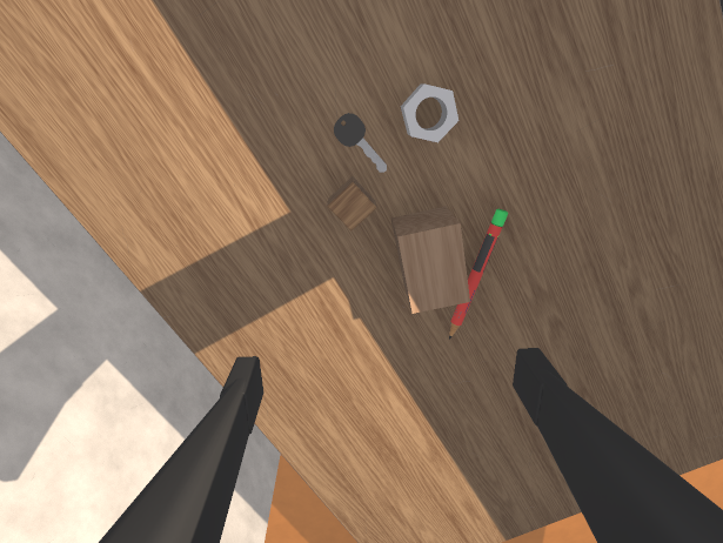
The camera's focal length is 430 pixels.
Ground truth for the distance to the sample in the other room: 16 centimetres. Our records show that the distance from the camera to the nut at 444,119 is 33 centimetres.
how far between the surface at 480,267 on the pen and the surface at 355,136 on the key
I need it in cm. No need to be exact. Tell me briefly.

Straight line: 16 centimetres.

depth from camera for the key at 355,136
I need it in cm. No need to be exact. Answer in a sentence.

The camera is 35 centimetres from the key at 355,136.

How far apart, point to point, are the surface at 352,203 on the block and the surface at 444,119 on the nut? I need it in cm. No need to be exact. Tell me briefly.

Straight line: 10 centimetres.

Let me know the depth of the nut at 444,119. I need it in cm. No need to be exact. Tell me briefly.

Depth: 33 centimetres.

